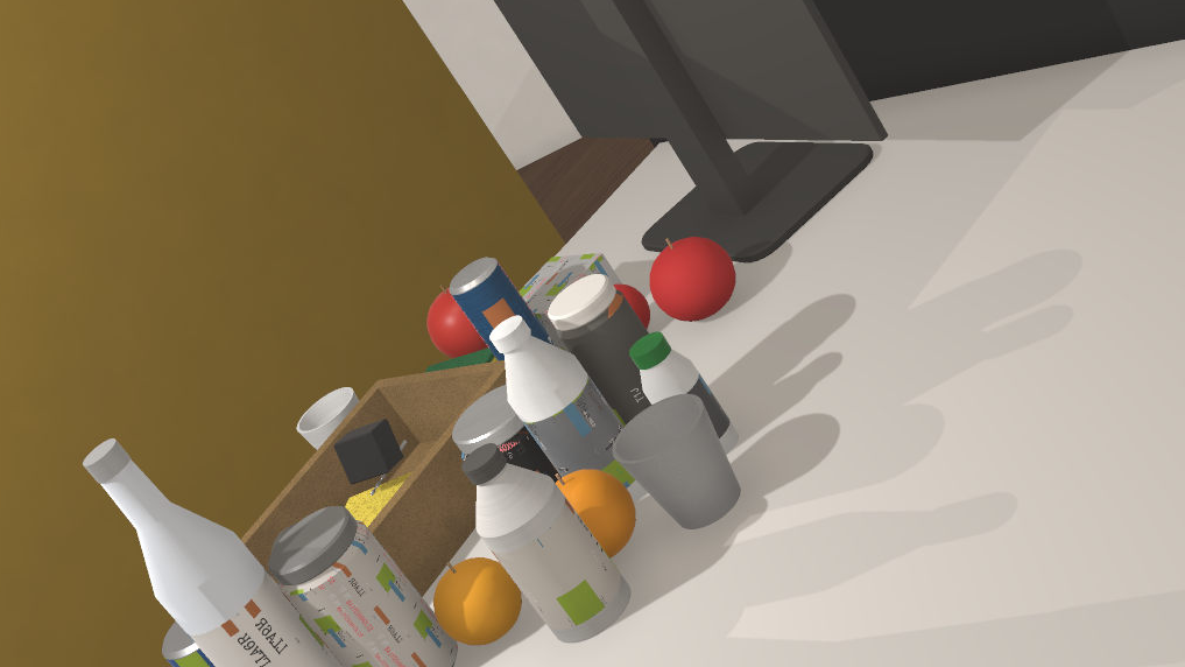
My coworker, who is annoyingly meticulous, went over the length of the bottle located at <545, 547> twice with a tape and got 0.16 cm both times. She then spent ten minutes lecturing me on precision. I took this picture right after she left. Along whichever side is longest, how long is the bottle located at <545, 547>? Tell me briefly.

0.16 cm can't be right. It looks like about 0.16 m.

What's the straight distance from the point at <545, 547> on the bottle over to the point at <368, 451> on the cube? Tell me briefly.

About 0.36 m, straight-line.

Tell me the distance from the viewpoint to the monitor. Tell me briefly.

Roughly 1.63 m from the viewpoint.

